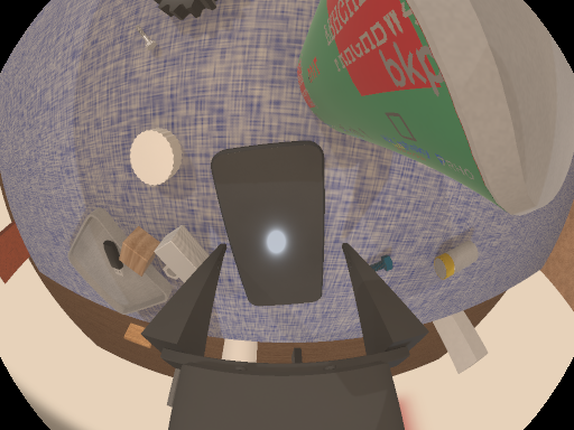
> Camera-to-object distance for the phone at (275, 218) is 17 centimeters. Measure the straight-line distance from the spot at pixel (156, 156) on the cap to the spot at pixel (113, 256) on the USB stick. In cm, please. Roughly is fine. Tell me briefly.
I get 16 centimeters.
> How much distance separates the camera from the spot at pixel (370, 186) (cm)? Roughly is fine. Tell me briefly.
The camera is 17 centimeters from the spot at pixel (370, 186).
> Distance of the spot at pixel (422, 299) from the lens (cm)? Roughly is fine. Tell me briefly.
That's 27 centimeters.
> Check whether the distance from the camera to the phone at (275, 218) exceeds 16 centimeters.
yes
